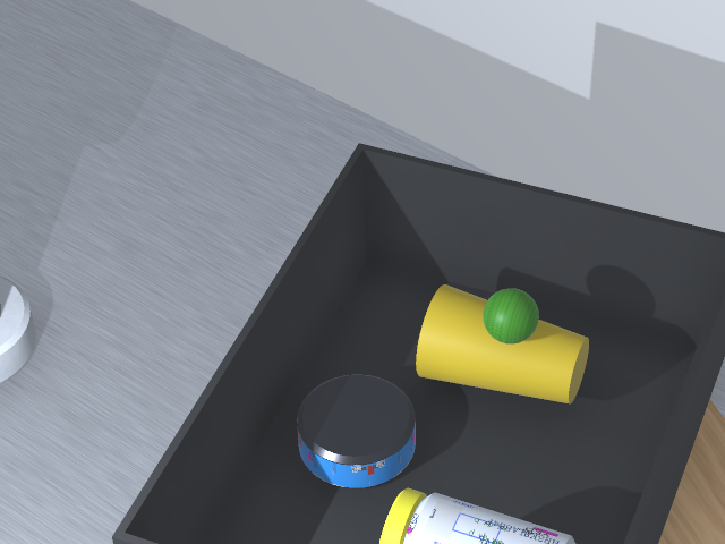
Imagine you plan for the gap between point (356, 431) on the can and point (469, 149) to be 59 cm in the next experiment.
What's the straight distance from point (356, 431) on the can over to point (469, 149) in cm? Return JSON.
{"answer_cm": 71}
